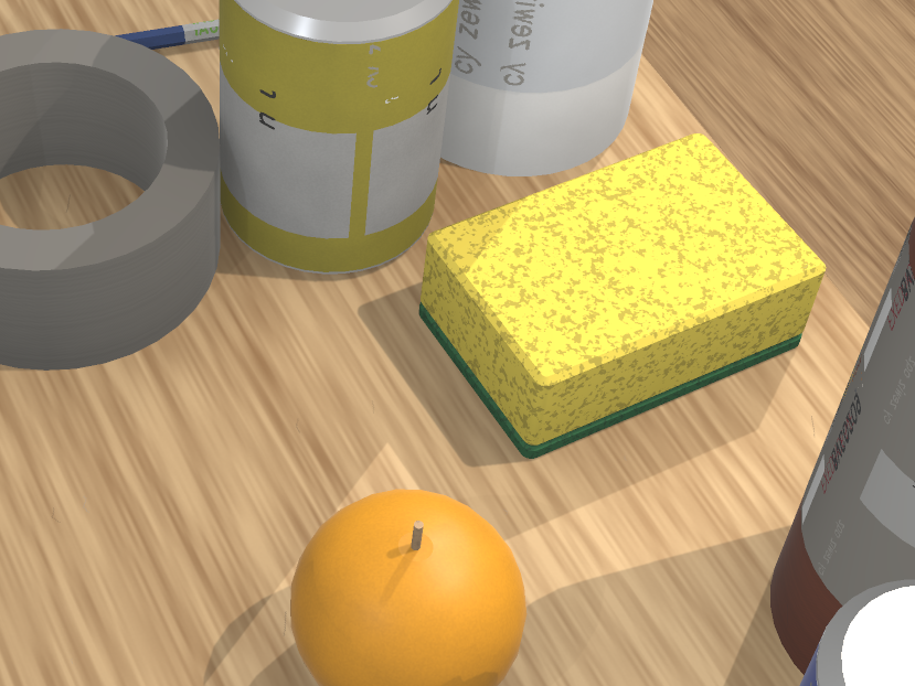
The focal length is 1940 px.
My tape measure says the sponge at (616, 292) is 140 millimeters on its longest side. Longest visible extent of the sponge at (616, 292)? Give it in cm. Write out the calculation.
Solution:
True size ≈ 14.0 cm (from the question)
Answer: 14.0 cm
